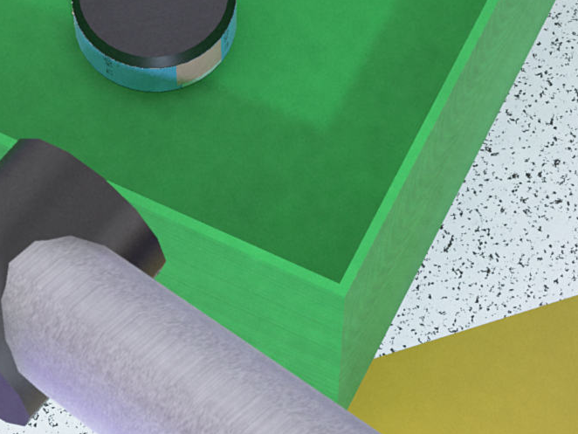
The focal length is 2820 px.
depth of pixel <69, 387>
88.9 cm.

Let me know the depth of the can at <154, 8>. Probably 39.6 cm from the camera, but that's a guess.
Around 144.9 cm.

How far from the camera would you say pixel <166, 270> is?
It's roughly 130.8 cm from the lens.

